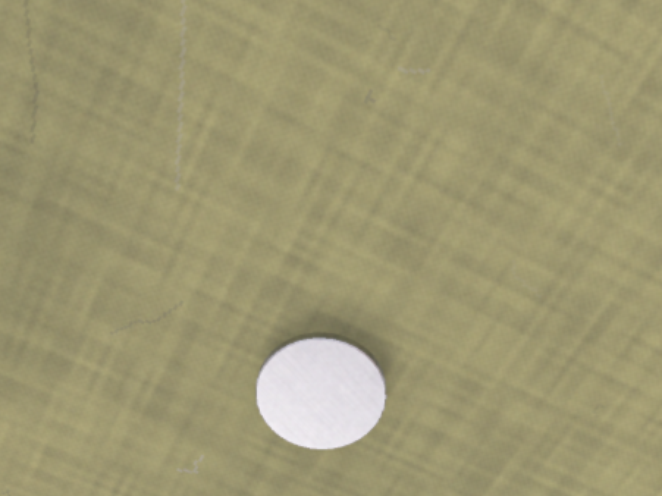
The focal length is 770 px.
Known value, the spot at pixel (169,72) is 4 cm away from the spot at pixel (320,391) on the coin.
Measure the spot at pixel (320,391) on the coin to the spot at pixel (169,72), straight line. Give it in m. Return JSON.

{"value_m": 0.04}

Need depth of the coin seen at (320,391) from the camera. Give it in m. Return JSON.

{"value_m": 0.091}

